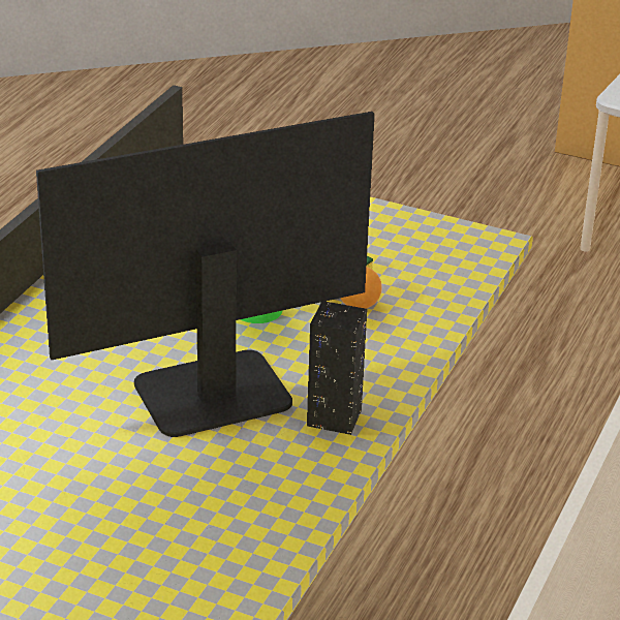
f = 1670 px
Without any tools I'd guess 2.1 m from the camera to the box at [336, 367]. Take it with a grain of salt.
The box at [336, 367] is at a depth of 2.5 m.
